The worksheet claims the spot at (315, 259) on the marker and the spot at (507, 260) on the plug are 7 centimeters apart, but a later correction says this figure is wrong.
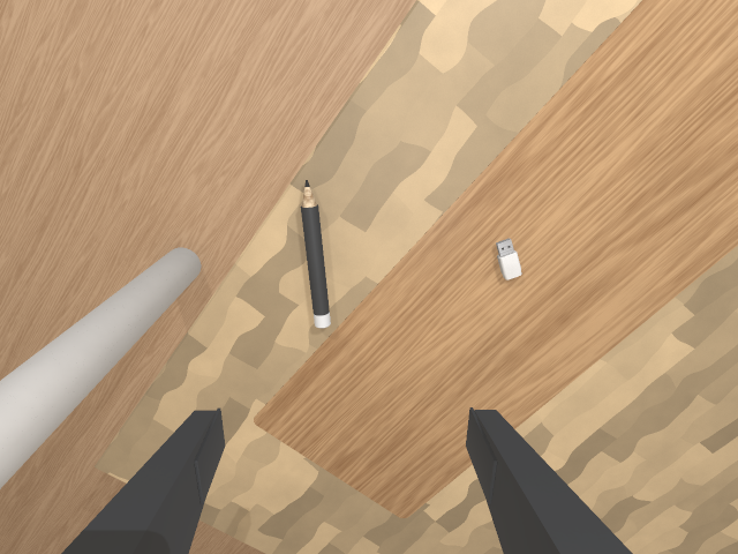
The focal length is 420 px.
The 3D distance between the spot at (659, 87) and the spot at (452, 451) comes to 37 centimeters.
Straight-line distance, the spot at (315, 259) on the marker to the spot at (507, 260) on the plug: 16 centimeters.
